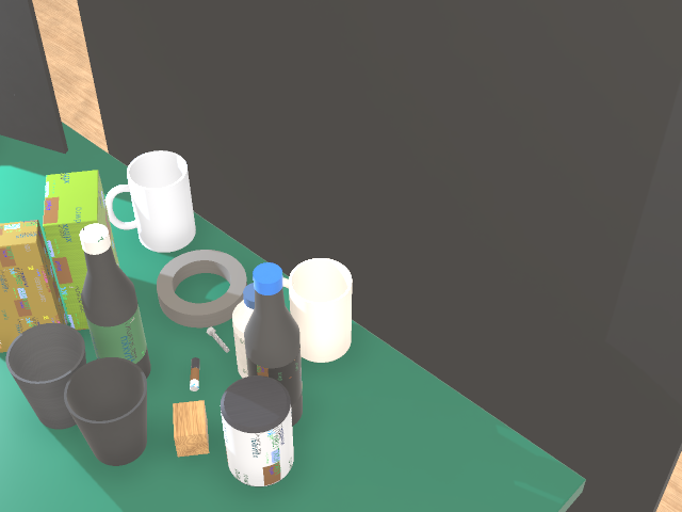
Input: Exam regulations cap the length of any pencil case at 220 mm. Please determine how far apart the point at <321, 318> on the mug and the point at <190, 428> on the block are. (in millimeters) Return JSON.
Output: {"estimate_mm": 195}
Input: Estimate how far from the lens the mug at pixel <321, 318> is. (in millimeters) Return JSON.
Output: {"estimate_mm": 1182}
